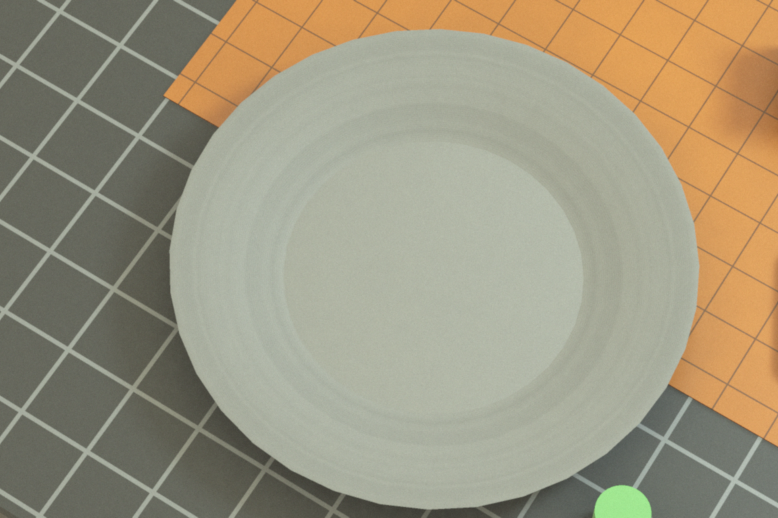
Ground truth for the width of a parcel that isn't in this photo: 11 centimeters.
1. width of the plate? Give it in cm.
23.9 cm
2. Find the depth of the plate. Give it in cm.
110.4 cm
